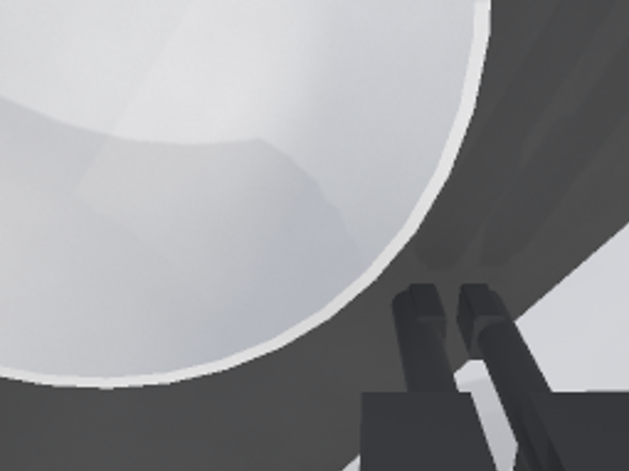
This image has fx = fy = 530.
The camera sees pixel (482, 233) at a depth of 0.148m.
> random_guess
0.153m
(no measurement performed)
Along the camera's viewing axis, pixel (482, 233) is 0.148m out.
